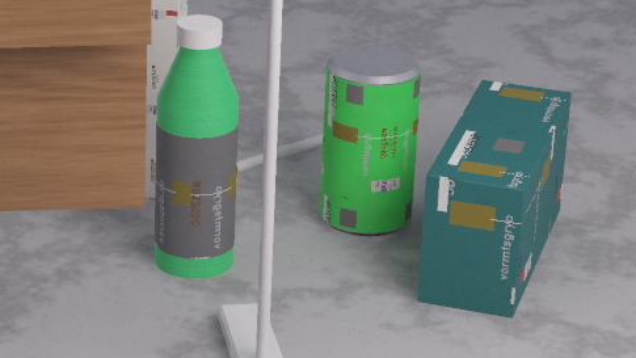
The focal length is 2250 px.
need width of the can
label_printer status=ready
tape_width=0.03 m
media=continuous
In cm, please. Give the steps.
Depth ~ 156.8 cm
Edges: (323, 137), (416, 143)
Size in pixels = sqrt((416 - 323)**2 + (143 - 137)**2) = 93 px
True size = depth * size in pixels / focal length = 156.8 * 93 / 2250 = 6.5 cm
